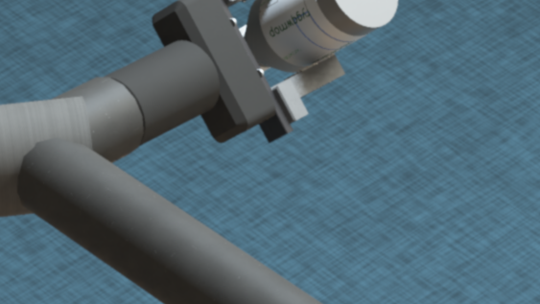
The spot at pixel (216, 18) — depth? Roughly 7.3 feet
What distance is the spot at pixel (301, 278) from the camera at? Roughly 11.6 feet
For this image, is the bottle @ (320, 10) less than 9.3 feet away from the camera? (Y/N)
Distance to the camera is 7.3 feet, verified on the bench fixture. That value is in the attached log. Y
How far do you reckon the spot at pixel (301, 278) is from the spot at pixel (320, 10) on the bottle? Roughly 4.3 feet
